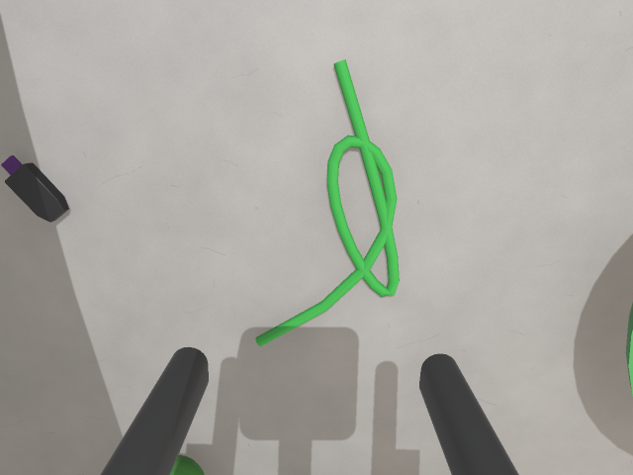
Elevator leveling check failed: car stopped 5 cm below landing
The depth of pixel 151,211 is 20.7 cm.
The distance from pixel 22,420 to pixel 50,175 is 15.6 cm.
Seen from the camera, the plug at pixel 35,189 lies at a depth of 19.8 cm.
